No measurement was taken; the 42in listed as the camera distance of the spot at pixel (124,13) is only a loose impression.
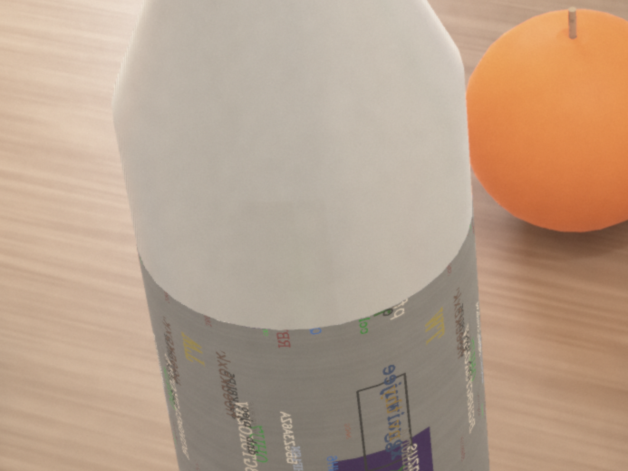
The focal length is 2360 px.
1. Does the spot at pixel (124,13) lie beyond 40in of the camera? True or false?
False
